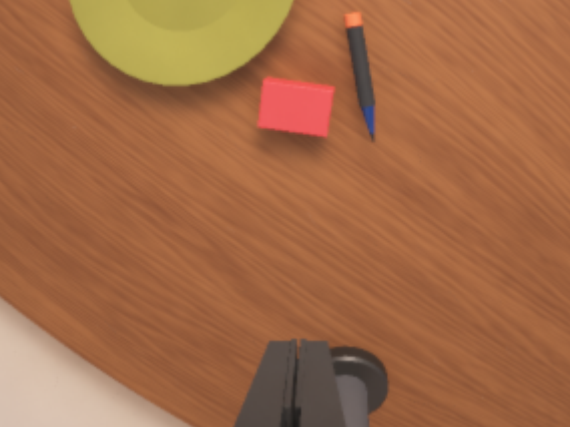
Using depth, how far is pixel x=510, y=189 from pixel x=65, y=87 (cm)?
Straight line: 41.6 cm.
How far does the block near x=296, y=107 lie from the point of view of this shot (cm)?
About 40.9 cm.
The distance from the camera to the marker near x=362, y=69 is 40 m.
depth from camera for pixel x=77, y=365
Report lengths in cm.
Somewhere near 70.7 cm.
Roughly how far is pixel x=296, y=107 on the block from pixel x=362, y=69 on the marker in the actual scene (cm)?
My estimate is 6.1 cm.
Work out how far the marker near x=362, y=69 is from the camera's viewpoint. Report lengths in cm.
40 m can't be right. It looks like about 40.3 cm.
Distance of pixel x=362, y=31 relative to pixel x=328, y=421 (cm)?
It comes to 34.5 cm.
